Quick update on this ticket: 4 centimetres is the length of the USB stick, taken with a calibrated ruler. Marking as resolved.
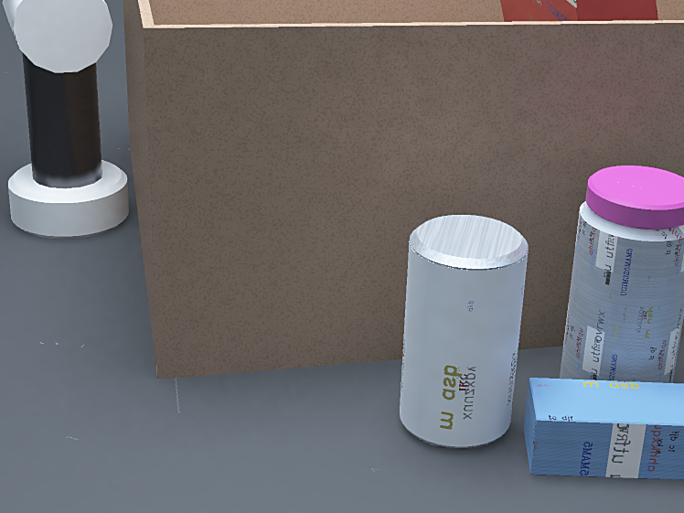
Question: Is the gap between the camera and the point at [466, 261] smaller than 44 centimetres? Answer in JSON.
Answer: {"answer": false}

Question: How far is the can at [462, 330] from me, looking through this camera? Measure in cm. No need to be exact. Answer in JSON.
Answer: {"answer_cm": 67}

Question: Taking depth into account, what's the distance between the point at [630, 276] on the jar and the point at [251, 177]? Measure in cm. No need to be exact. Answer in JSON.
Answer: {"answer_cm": 23}

